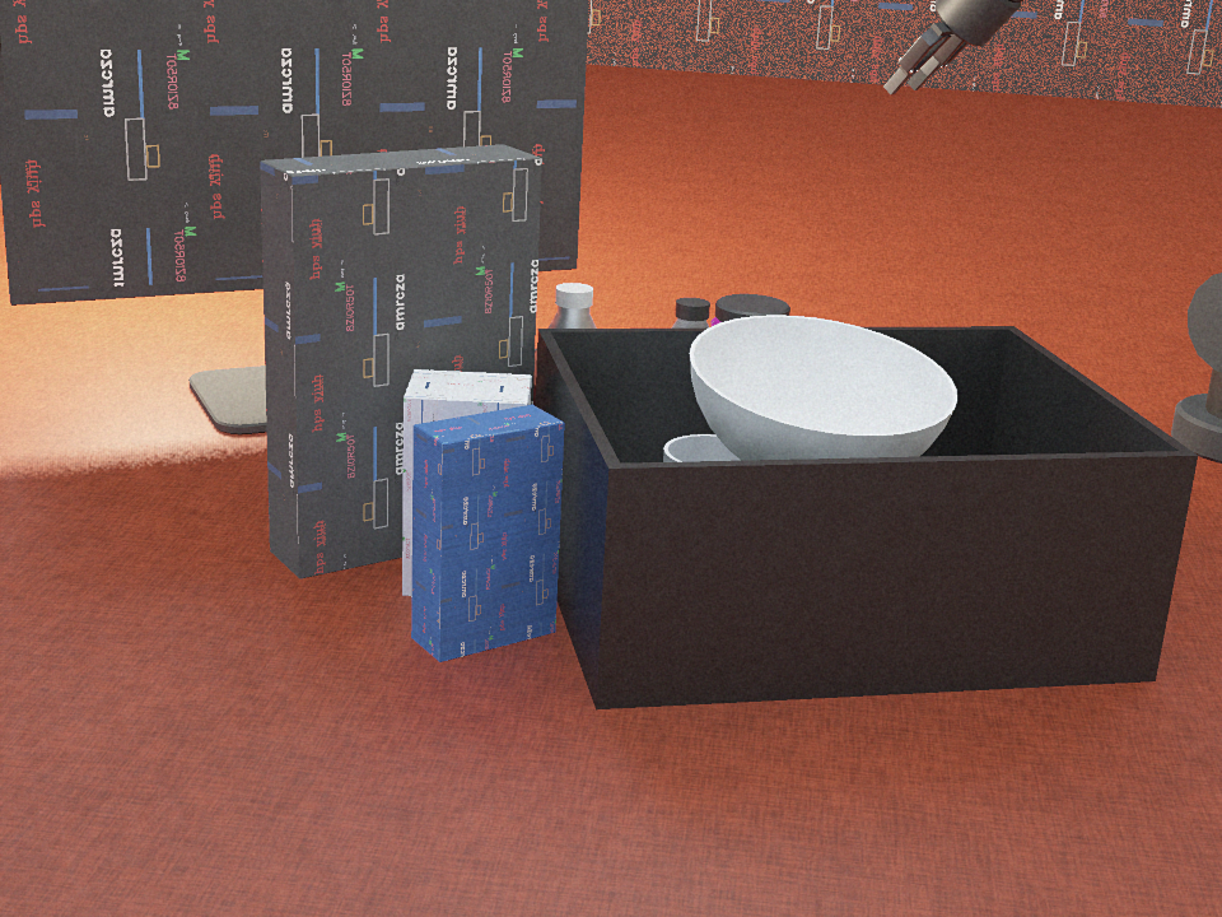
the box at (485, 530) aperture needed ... 103 mm.
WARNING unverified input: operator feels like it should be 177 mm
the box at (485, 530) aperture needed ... 103 mm.
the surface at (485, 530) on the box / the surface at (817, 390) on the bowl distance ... 317 mm.
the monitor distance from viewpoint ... 1497 mm.
